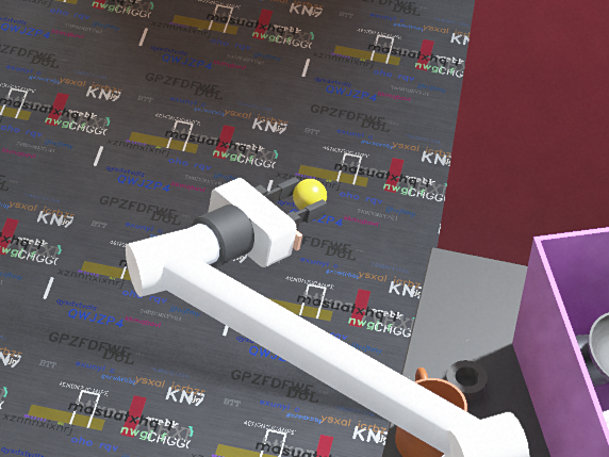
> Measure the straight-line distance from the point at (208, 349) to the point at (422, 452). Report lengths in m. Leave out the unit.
1.25
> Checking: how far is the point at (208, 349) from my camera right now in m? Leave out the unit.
4.01
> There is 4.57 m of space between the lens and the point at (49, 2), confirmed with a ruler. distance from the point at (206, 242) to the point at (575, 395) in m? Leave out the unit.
0.49
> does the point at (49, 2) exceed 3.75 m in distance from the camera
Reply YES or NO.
YES
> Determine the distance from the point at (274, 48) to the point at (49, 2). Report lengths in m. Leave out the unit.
0.48
